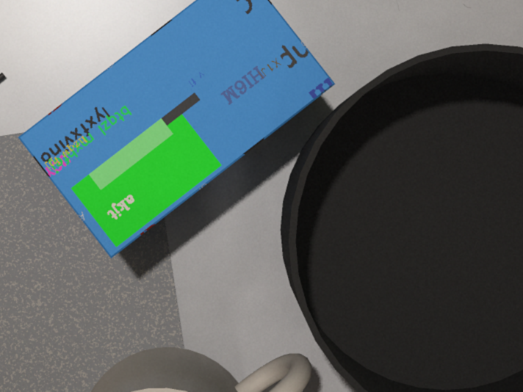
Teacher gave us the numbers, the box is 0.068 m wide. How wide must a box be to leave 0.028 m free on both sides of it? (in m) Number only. 0.124
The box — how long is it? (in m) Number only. 0.127
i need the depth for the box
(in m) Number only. 0.537
